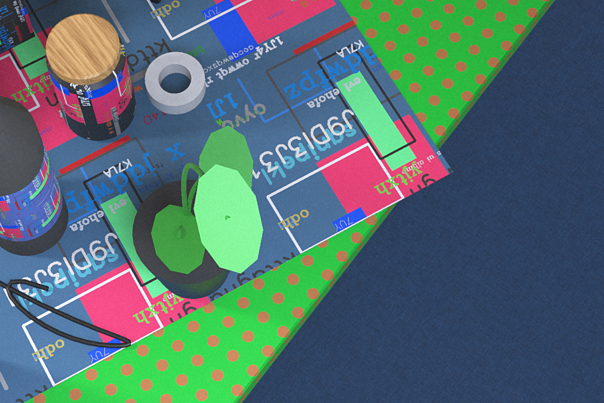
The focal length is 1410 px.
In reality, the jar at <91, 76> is 0.07 m wide.
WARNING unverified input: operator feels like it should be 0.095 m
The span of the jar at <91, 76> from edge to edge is 0.07 m.
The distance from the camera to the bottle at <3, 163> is 1.142 m.
